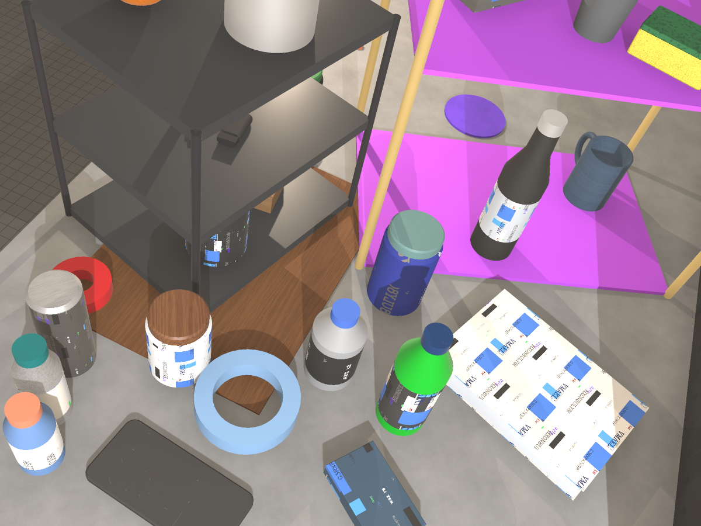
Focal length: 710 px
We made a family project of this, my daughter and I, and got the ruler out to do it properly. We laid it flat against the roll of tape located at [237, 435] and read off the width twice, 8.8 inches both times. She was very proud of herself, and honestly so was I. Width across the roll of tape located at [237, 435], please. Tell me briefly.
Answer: For the roll of tape located at [237, 435], the width is 8.8 inches.
